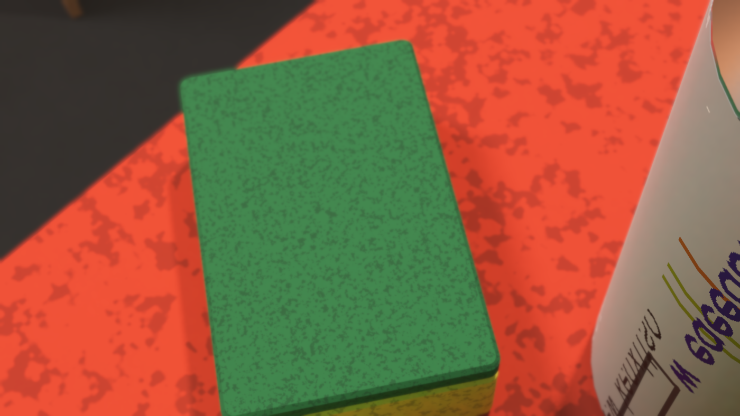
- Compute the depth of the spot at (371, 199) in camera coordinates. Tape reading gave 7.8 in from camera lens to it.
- 7.8 in
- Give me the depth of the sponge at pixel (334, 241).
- 7.6 in
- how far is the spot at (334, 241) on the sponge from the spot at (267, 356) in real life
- 1 in
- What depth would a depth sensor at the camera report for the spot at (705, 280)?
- 5.3 in
